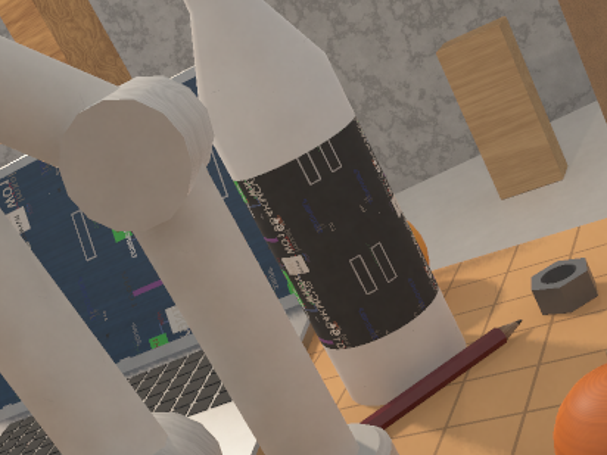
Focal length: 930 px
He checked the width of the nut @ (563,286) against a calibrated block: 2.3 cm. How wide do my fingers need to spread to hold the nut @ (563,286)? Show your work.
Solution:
Physical size: about 2.3 cm, as given
Answer: 2.3 cm
